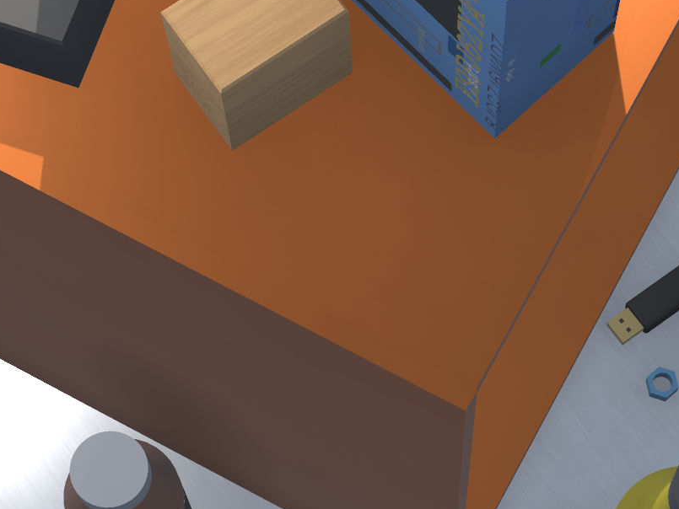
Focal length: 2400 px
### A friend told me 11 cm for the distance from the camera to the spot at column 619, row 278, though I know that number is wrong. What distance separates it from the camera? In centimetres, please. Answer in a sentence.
The spot at column 619, row 278 has a depth from the camera of 108.7 centimetres.

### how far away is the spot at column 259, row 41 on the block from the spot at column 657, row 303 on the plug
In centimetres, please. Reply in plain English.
Straight-line distance, the spot at column 657, row 303 on the plug to the spot at column 259, row 41 on the block: 39.3 centimetres.

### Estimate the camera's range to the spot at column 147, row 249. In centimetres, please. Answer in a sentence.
The depth of the spot at column 147, row 249 is 76.9 centimetres.

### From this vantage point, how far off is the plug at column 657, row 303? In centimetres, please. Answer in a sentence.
The plug at column 657, row 303 sits 107.7 centimetres from the camera.

